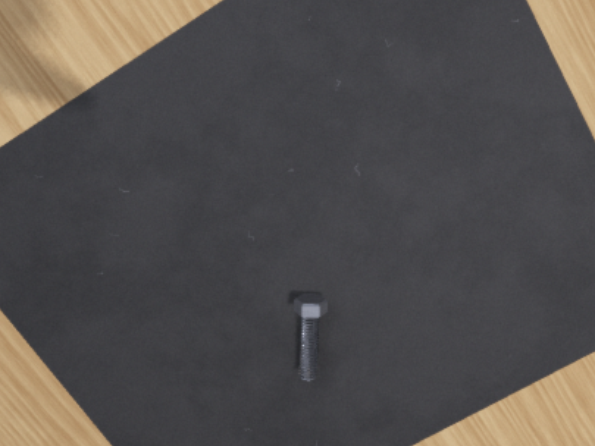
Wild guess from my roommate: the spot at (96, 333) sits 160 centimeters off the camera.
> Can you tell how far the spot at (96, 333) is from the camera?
around 33.4 centimeters
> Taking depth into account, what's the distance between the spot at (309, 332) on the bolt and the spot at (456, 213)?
around 10 centimeters
